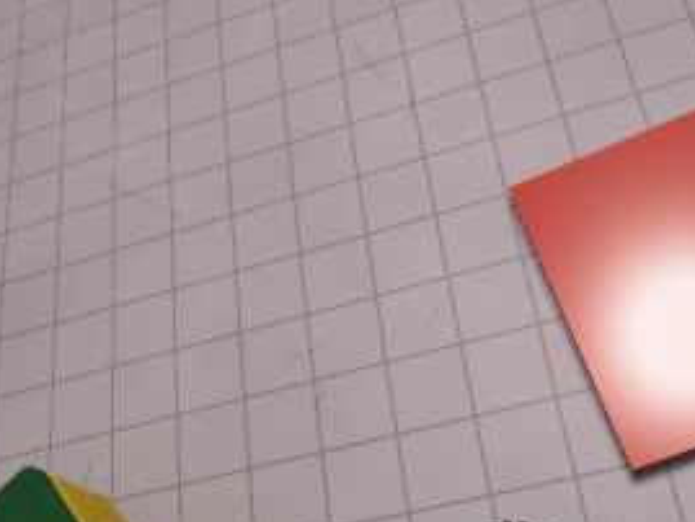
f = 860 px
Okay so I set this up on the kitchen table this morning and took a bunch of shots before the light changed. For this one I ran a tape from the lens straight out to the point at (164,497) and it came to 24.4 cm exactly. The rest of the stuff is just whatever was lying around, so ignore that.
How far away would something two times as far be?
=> 48.8 cm
